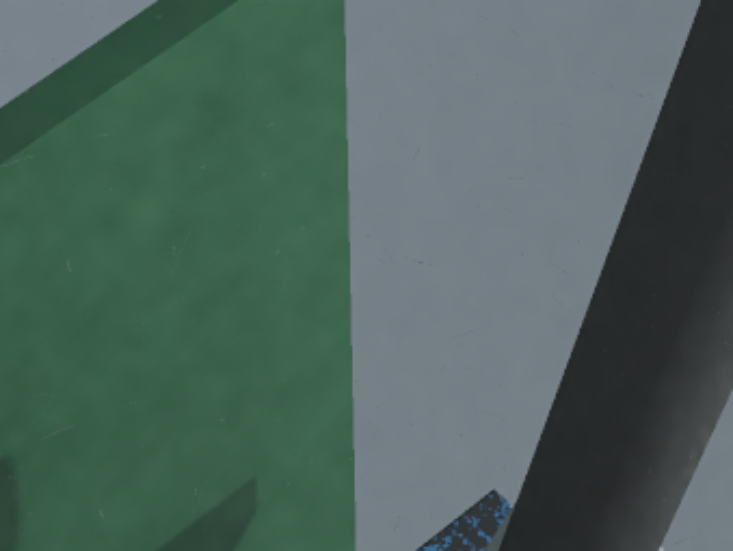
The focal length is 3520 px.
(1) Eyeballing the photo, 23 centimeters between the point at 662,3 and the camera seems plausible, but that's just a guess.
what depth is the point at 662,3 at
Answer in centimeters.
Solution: About 251.1 centimeters
